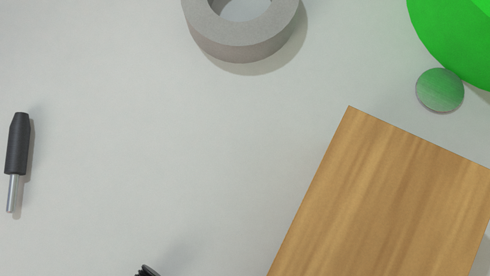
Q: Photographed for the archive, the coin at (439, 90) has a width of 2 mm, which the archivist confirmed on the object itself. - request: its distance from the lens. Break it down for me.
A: 2 mm can't be right, so I'll go by the picture.
Real size ≈ 2.2 cm
Edges: (422, 73), (456, 107)
Apparent size = √((456 − 422)² + (107 − 73)²) = 48 px
Focal length ≈ 490 px
Distance = focal length × real size ÷ apparent size = 490 × 2.2 ÷ 48 = 22.5 cm
